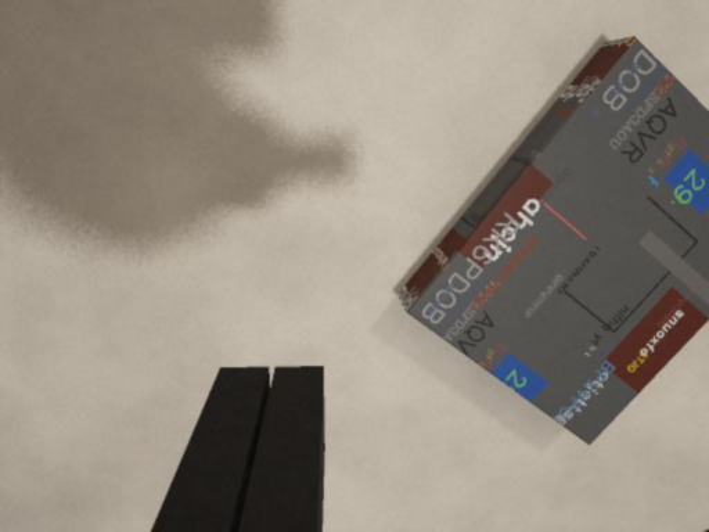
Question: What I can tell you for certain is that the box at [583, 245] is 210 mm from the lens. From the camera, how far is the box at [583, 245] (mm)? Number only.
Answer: 210

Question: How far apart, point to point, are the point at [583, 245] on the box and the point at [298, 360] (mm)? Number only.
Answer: 120

